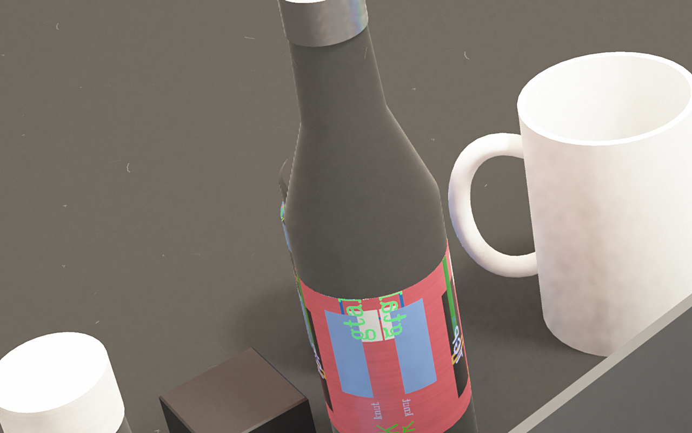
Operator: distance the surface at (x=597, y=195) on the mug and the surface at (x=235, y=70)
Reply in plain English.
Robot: Straight-line distance, the surface at (x=597, y=195) on the mug to the surface at (x=235, y=70): 39.1 centimetres.
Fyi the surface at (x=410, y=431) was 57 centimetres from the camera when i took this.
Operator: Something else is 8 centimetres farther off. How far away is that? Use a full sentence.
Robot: It works out to 65 centimetres.
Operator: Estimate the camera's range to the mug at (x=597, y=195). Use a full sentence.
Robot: The camera depth at the mug at (x=597, y=195) is 60.6 centimetres.
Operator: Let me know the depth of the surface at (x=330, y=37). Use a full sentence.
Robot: Relative to the camera, the surface at (x=330, y=37) sits at a depth of 49.5 centimetres.
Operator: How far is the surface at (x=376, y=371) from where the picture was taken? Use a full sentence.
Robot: The camera depth at the surface at (x=376, y=371) is 55.4 centimetres.
